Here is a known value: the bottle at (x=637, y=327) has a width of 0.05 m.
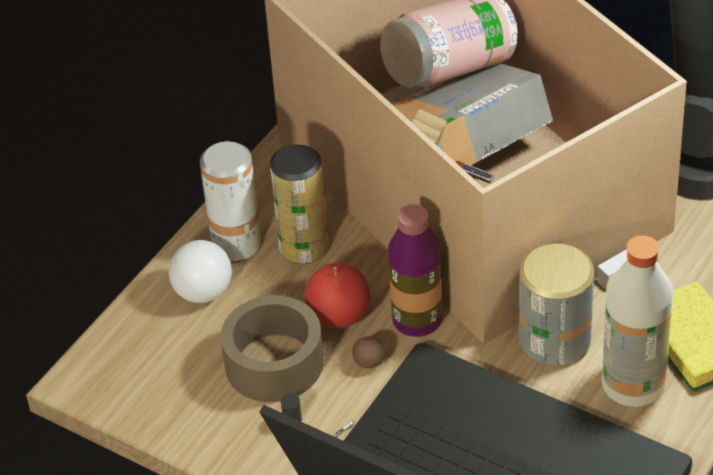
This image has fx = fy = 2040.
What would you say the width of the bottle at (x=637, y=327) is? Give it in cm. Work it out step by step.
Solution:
Physical size ≈ 5.0 cm (given)
No estimate is needed, so the answer is 5.0 cm.
